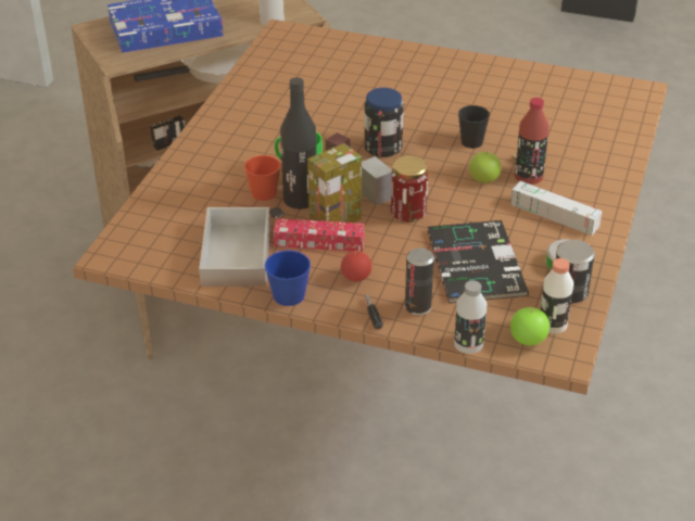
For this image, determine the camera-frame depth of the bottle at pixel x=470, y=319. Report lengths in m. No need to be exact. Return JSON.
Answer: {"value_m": 2.3}
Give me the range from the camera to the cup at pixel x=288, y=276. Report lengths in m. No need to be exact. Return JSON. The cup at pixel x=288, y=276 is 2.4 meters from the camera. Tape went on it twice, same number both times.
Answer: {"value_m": 2.4}
